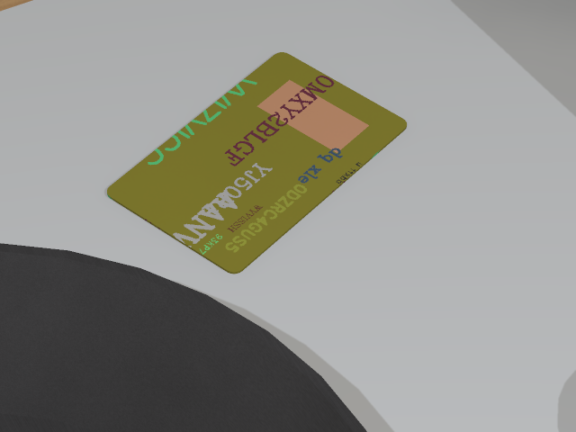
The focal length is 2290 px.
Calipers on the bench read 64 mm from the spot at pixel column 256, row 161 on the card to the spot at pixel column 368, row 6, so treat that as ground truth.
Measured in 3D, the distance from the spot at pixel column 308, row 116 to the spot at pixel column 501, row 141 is 48 mm.
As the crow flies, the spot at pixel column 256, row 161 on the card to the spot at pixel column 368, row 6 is 64 mm.
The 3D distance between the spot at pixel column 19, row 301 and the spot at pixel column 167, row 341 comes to 33 mm.
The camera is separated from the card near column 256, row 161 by 550 mm.
